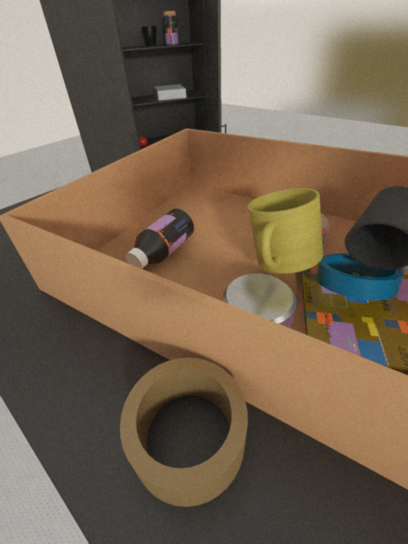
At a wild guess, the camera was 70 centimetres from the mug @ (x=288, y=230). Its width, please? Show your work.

Distance from the camera ≈ 35.5 cm
Edges: (253, 237), (320, 225)
Size in the image = √((320 − 253)² + (237 − 225)²) = 68 px
Focal length ≈ 290 px
Actual size = distance from the camera × size in the image / focal length = 35.5 × 68 / 290 = 8.3 cm
